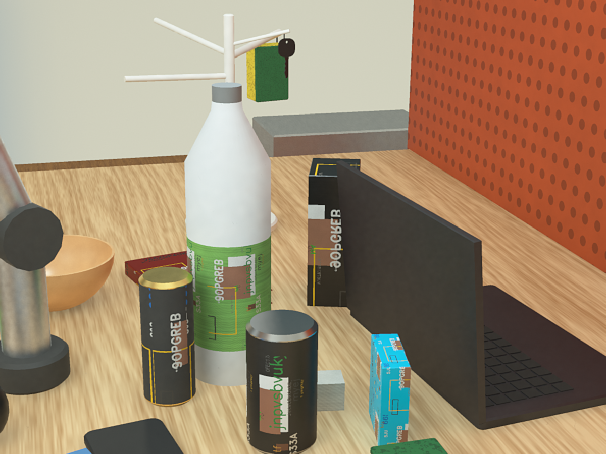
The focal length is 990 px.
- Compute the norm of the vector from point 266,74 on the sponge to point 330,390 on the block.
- 710 millimeters
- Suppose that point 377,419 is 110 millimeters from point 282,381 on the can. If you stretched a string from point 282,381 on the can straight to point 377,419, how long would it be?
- 110 millimeters
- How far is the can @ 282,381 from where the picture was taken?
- 898 millimeters
